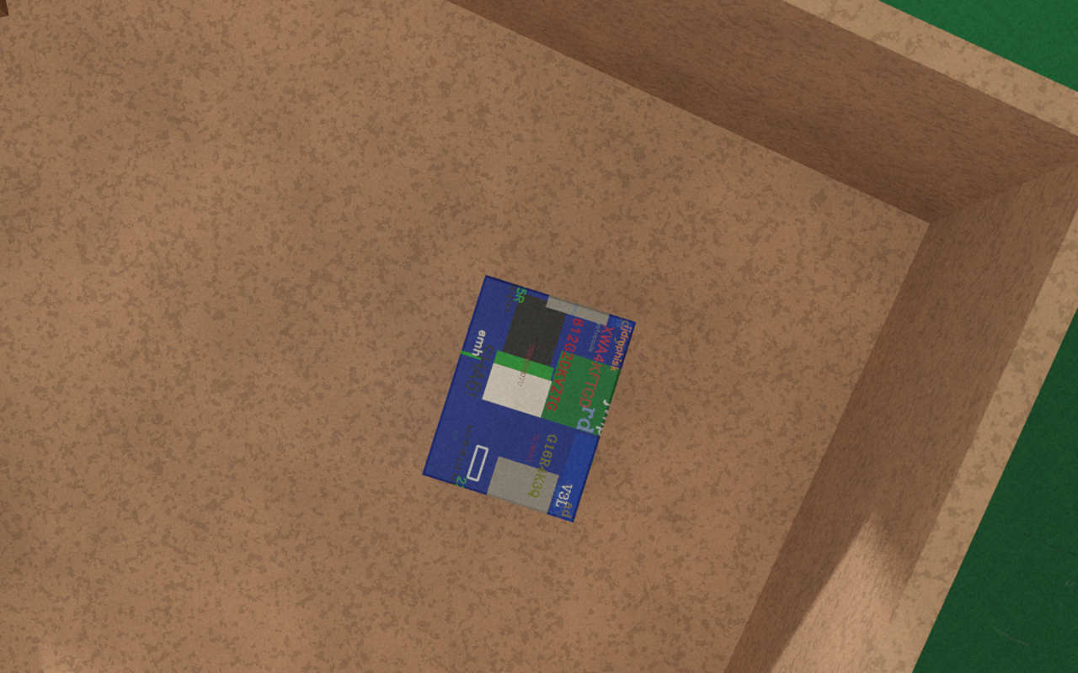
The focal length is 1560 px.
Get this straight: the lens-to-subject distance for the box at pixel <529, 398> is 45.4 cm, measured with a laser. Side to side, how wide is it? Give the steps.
Distance ~ 45.4 cm (as stated)
Opposite edges: (454, 374), (604, 422)
Span in the image = sqrt((604 - 454)**2 + (422 - 374)**2) = 157 px
Actual span = distance * span in the image / focal length = 45.4 * 157 / 1560 = 4.6 cm
